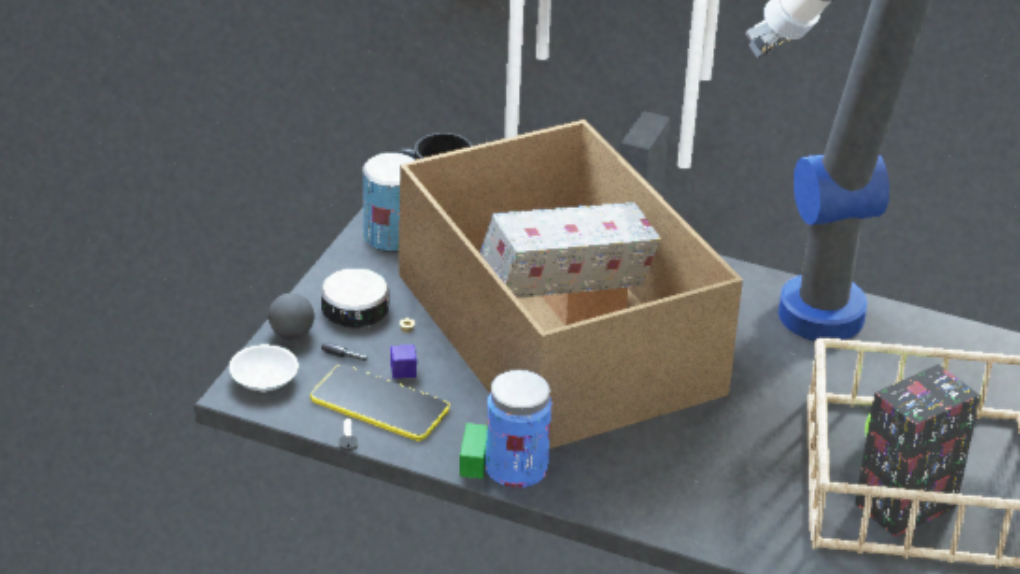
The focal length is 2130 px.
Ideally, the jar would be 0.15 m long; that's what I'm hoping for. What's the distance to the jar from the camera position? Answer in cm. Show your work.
True size ≈ 13.2 cm
Opposite edges: (515, 487), (521, 371)
Size in pixels = √((521 − 515)² + (487 − 371)²) = 116 px
Depth = focal length × true size ÷ size in pixels = 2130 × 13.2 ÷ 116 = 242.4 cm
